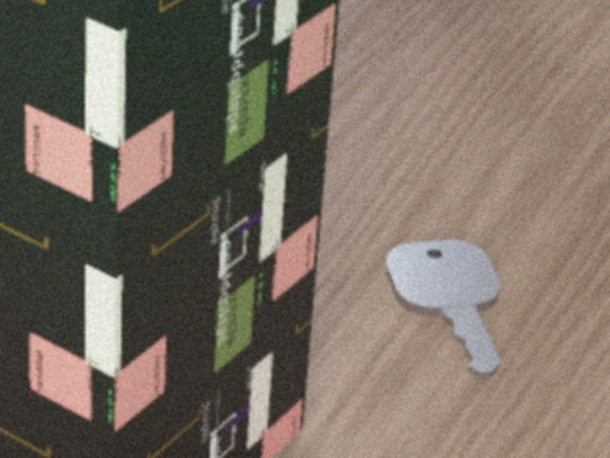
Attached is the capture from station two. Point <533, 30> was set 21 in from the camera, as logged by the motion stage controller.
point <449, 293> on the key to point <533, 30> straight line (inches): 5.1
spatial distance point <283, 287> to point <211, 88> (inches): 2.4
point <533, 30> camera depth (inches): 21
